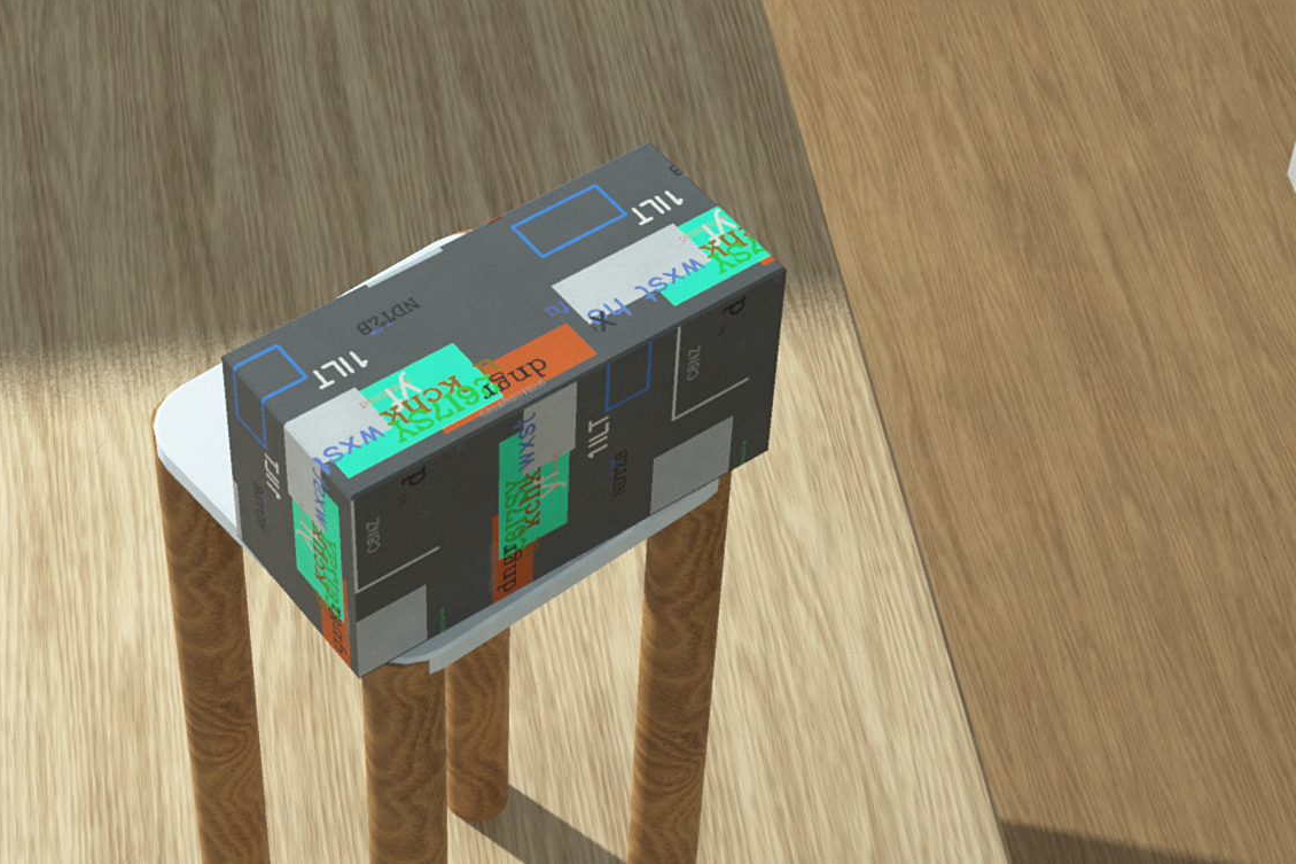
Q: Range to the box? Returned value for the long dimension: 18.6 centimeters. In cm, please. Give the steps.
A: Actual size = 18.6 cm (your figure)
Opposite edges: (244, 543), (766, 251)
Size in the image = √((766 - 244)² + (543 - 251)²) = 598 px
Focal length ≈ 3180 px
Depth = focal length × actual size / size in the image = 3180 × 18.6 / 598 = 98.9 cm
